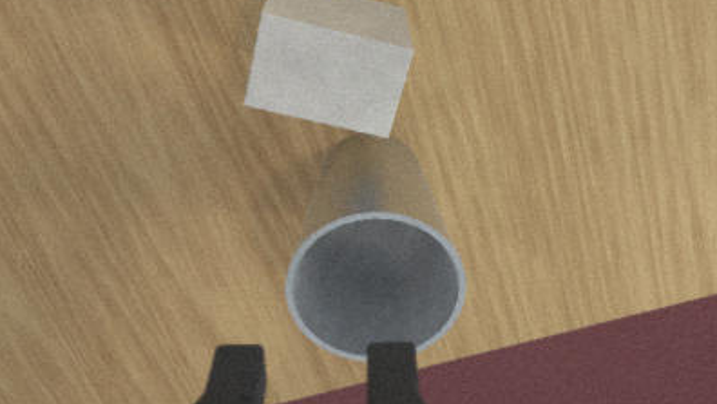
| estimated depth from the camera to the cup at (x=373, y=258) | 411 mm. |
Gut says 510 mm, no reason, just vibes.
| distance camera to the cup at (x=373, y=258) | 411 mm. |
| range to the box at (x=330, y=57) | 326 mm. |
